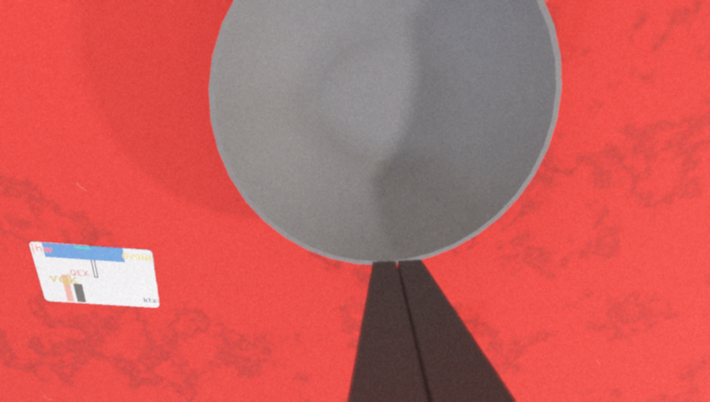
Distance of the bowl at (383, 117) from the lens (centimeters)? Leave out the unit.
24.2
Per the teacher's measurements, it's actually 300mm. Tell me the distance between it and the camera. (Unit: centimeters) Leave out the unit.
30
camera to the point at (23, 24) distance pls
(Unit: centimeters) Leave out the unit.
26.8
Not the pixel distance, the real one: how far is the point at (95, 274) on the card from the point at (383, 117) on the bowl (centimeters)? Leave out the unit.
30.5
